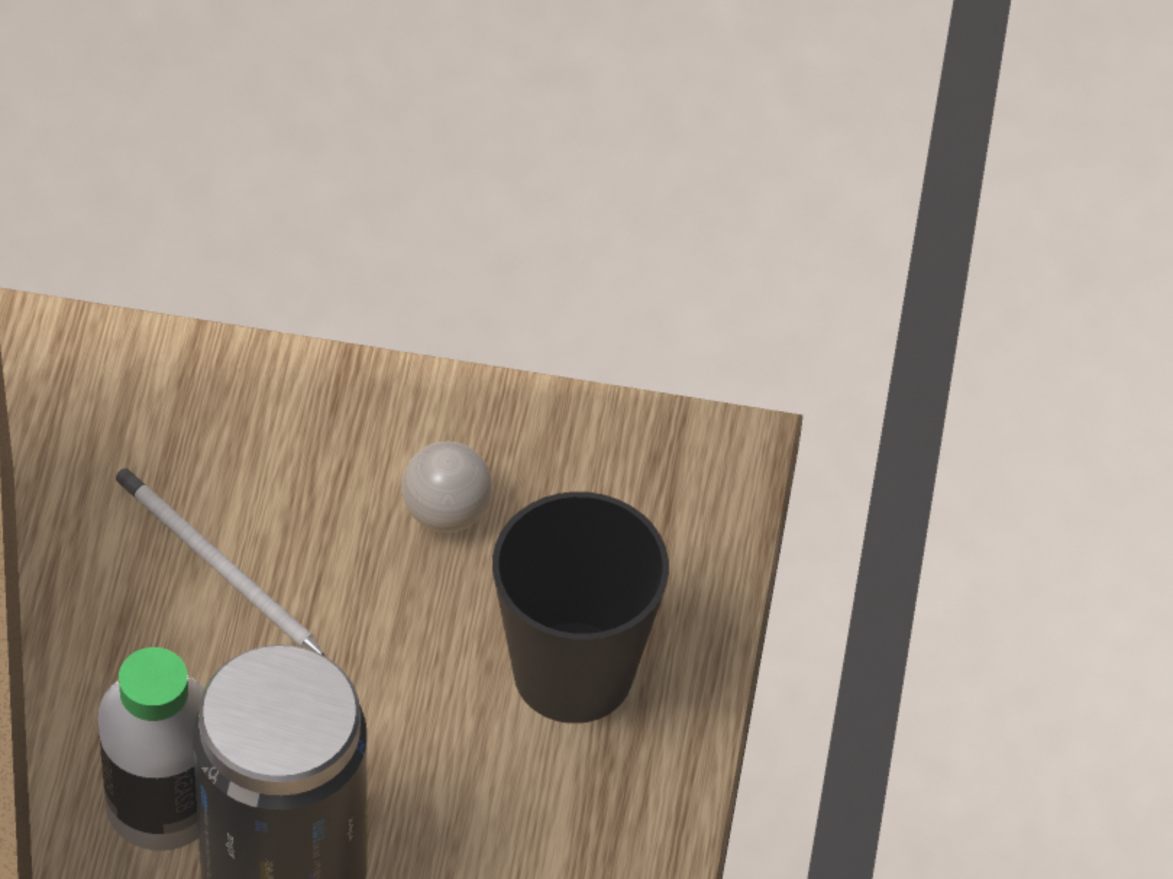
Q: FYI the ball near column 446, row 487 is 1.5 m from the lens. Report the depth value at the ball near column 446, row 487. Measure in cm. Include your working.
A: Distance from the camera = 150.0 cm (as stated)
No estimate is needed, so the answer is 150.0 cm.
